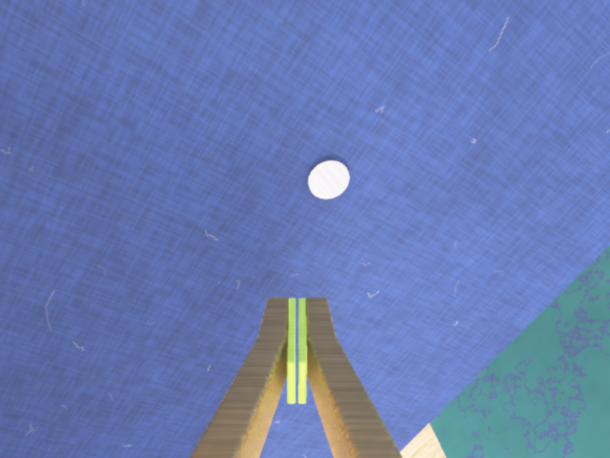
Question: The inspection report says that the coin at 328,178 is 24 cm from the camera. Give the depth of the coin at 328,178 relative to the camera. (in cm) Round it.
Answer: 24 cm

